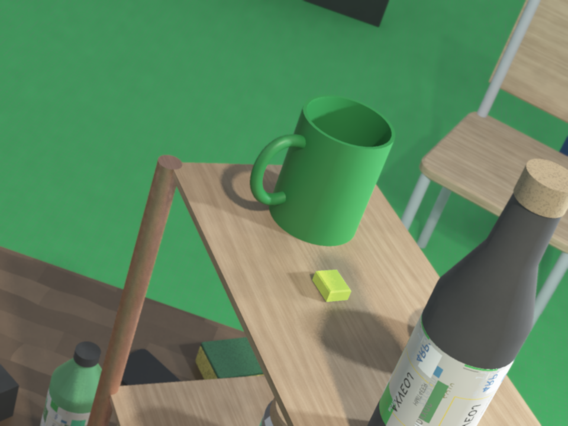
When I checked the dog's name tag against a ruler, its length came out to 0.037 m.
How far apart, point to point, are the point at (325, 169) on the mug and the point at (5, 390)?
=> 0.657 m or so.
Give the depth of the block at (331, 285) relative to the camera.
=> Maybe 0.794 m.
